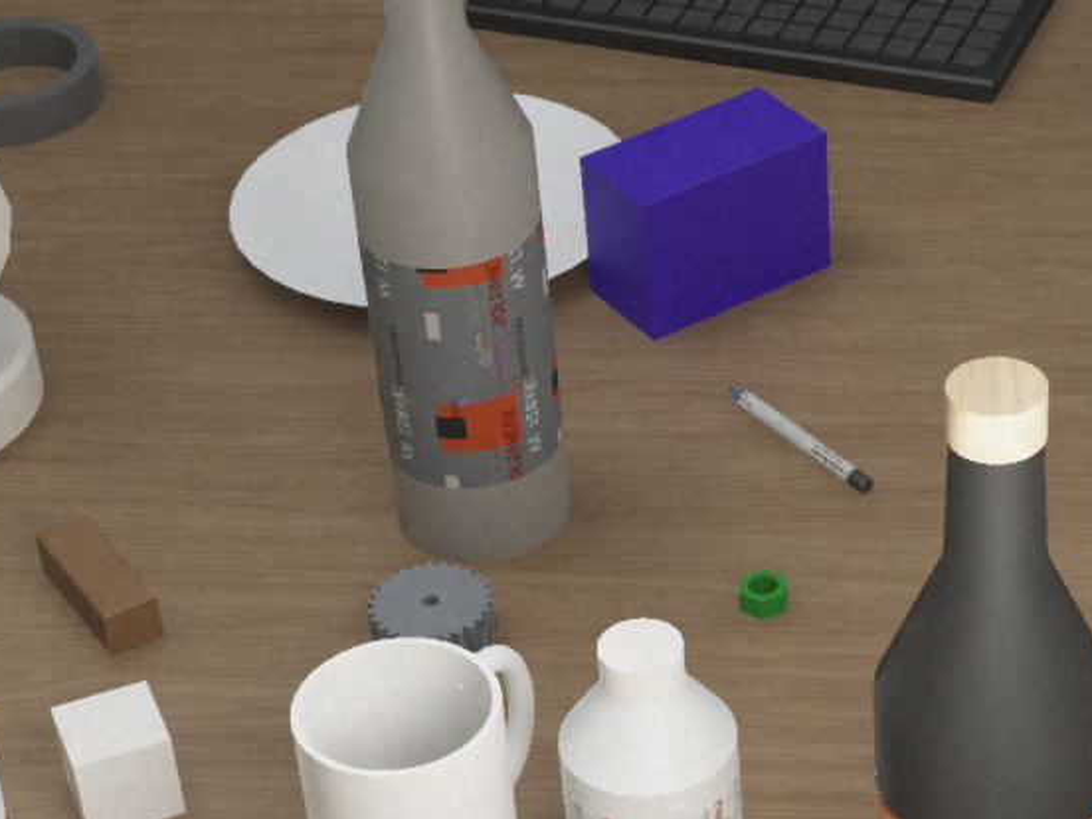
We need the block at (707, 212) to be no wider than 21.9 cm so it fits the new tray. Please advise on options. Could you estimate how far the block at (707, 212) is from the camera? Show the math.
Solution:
Physical size ~ 12.0 cm
Edge pixels: (588, 260), (825, 165)
Size in the image = sqrt((825 - 588)**2 + (260 - 165)**2) = 255 px
Focal length ~ 3180 px
Distance from the camera = focal length * physical size / size in the image = 3180 * 12.0 / 255 = 149.6 cm
